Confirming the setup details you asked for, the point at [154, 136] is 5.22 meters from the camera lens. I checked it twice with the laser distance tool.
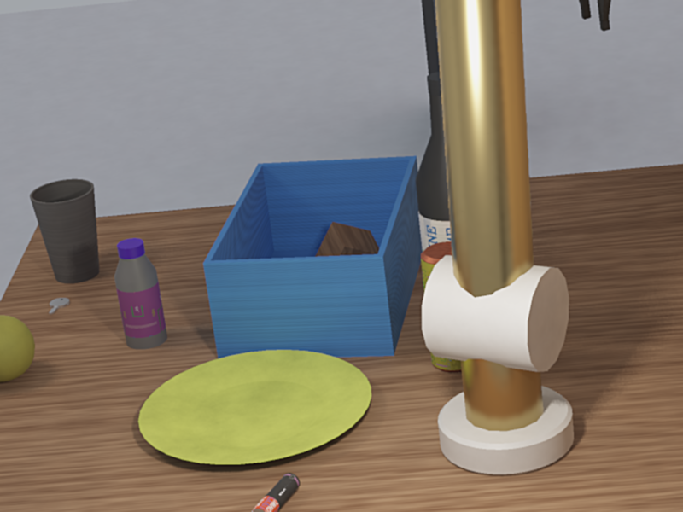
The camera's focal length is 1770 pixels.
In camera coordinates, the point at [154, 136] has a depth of 5.22 meters.
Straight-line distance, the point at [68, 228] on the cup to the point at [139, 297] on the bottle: 0.23 meters.
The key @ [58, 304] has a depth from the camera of 2.23 meters.
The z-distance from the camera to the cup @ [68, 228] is 2.25 meters.
